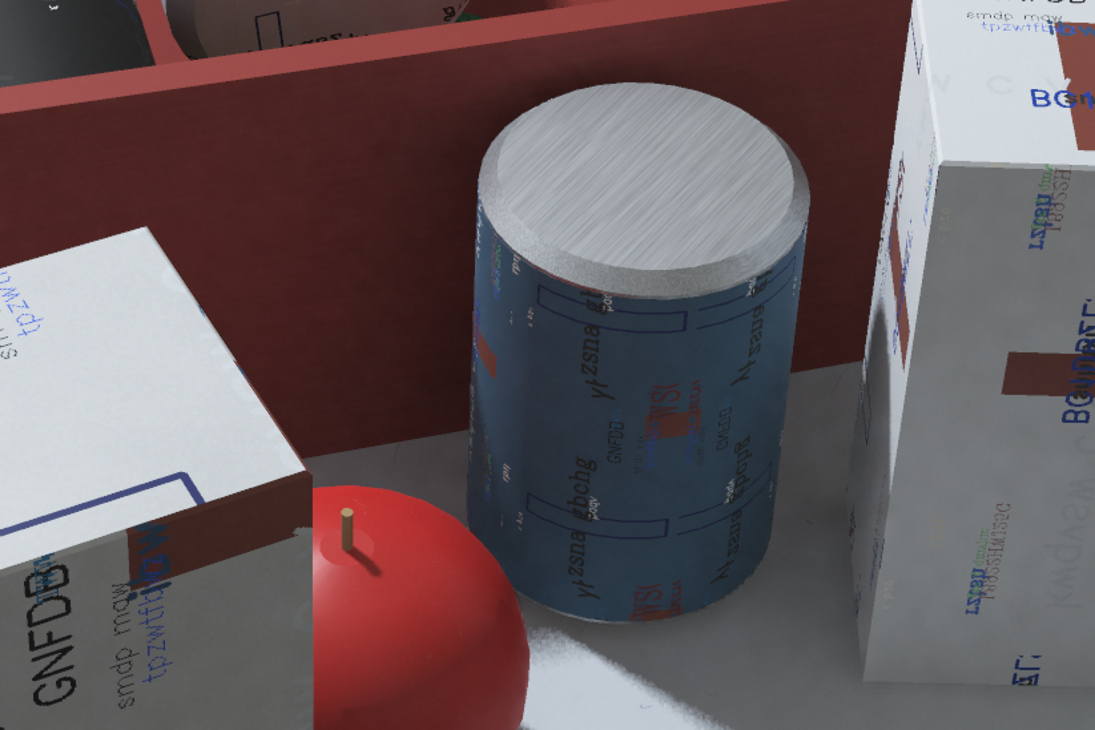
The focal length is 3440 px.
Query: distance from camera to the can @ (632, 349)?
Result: 0.747 metres
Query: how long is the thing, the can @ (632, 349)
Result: 0.126 metres
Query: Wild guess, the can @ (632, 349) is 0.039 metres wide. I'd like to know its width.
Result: 0.072 metres
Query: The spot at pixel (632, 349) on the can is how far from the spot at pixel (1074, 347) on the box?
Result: 0.095 metres
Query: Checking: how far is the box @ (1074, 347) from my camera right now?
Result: 0.732 metres
